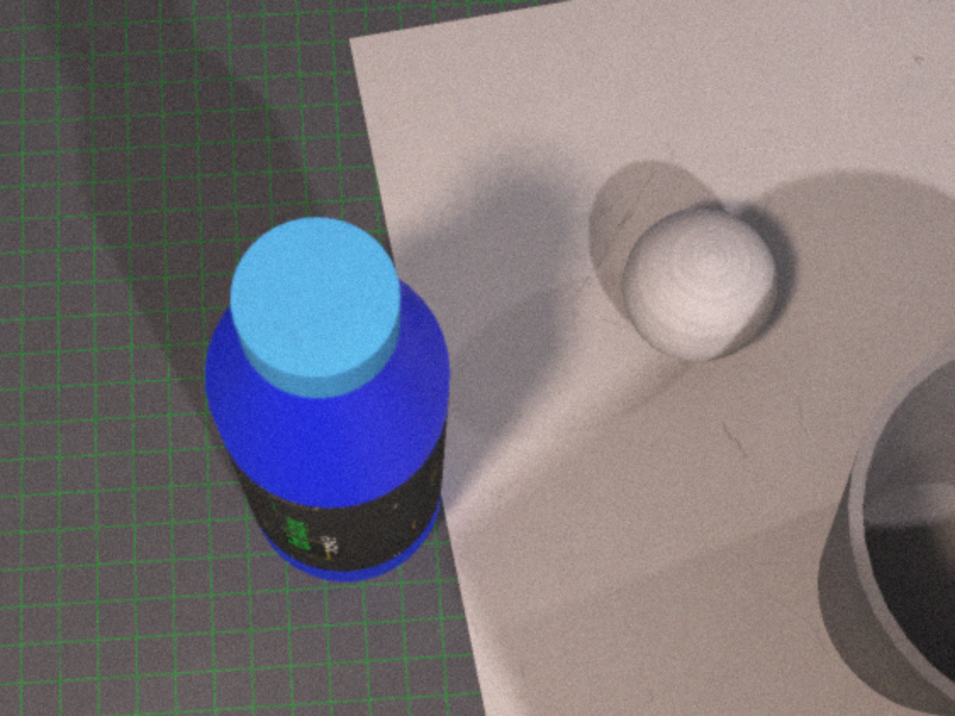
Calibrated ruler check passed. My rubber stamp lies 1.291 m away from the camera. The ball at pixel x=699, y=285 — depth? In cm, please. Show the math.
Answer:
True span ≈ 3.9 cm
Opposite edges: (626, 309), (772, 260)
Apparent span = √((772 − 626)² + (309 − 260)²) = 154 px
Focal length ≈ 1630 px
Distance = focal length × true span ÷ apparent span = 1630 × 3.9 ÷ 154 = 41.3 cm
